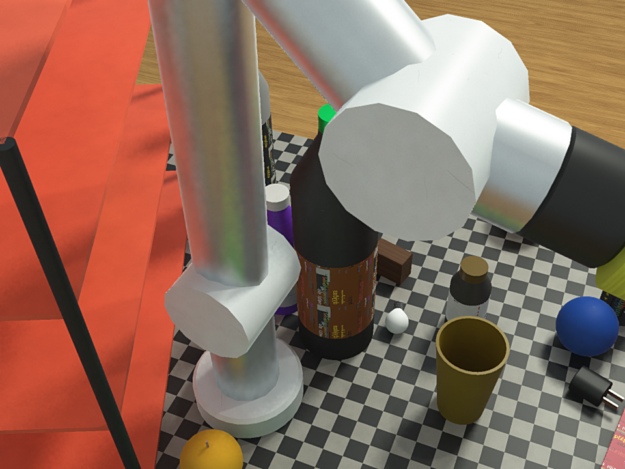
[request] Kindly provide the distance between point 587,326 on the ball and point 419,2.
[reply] Around 2.469 m
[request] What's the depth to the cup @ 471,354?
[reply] Around 0.786 m
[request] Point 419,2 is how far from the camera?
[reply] Around 3.04 m
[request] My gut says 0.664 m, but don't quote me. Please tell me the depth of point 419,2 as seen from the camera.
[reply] Around 3.04 m
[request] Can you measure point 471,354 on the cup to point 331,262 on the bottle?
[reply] Around 0.186 m
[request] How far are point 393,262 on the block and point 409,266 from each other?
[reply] Around 0.028 m
